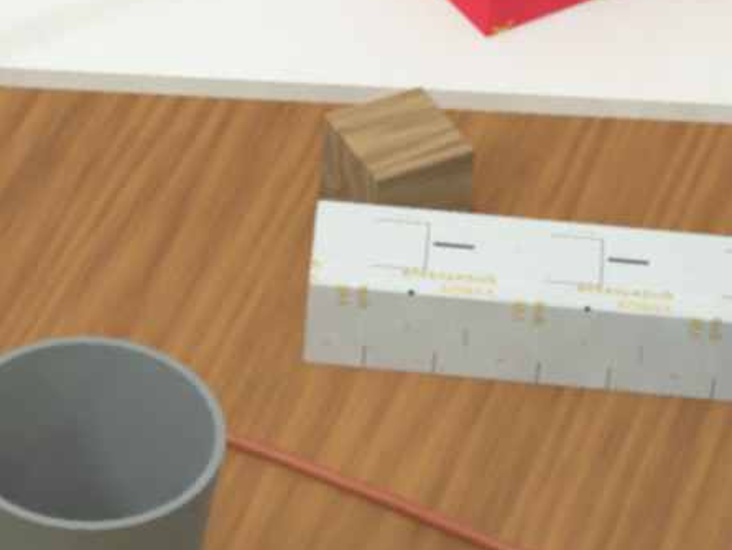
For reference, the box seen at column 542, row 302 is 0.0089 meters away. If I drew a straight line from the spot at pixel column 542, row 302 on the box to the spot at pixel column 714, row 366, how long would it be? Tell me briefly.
About 0.06 meters, straight-line.
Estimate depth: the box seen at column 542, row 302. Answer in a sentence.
0.0089 meters can't be right. It looks like about 1.52 meters.
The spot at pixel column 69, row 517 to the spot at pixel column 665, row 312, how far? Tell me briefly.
About 0.23 meters, straight-line.
